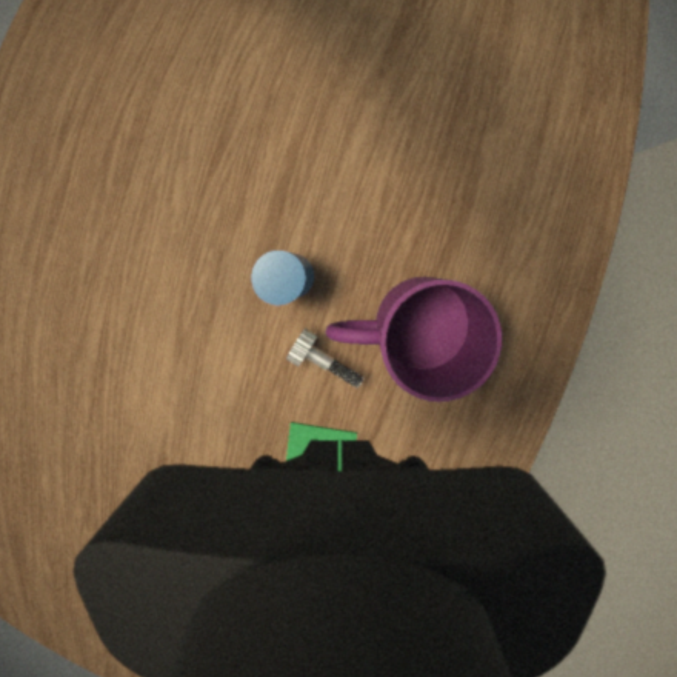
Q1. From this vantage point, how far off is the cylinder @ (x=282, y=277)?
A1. The z-distance from the camera to the cylinder @ (x=282, y=277) is 276 mm.

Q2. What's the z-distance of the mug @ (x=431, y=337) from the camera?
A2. The z-distance from the camera to the mug @ (x=431, y=337) is 331 mm.

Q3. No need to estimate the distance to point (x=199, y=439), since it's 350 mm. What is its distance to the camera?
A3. The depth of point (x=199, y=439) is 350 mm.

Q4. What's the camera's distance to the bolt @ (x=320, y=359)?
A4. Seen from the camera, the bolt @ (x=320, y=359) lies at a depth of 312 mm.

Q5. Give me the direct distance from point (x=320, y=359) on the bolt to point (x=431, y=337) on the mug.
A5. In the real scene, point (x=320, y=359) on the bolt and point (x=431, y=337) on the mug are separated by 88 mm, point to point.

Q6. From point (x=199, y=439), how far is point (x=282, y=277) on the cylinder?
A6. Straight-line distance, point (x=282, y=277) on the cylinder to point (x=199, y=439): 175 mm.

